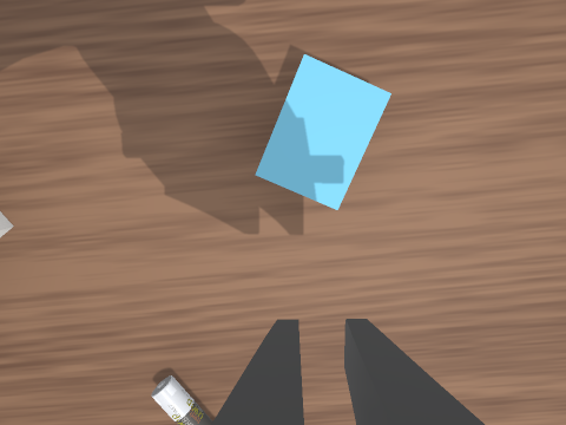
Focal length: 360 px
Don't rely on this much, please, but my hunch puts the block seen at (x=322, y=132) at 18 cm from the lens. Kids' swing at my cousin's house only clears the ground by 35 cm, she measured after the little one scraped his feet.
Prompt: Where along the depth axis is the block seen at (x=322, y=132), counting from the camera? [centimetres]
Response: 15.8 cm.

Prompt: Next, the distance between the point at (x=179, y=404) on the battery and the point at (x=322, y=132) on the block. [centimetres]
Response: 16.7 cm.

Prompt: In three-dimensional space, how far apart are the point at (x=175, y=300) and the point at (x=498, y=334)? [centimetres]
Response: 18.4 cm.

